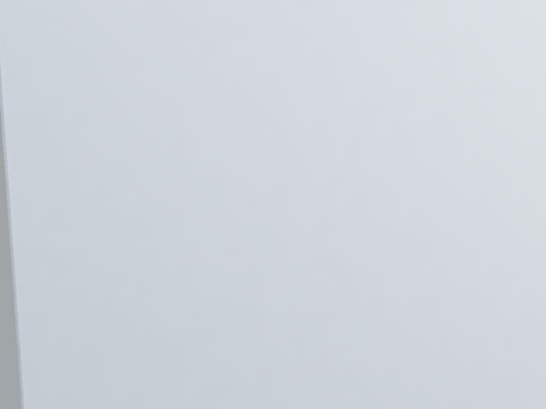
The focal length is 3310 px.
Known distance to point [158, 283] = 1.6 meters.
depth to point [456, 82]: 1.44 meters.
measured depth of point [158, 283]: 1.6 meters.
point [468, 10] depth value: 1.41 meters.
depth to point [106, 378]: 1.67 meters.
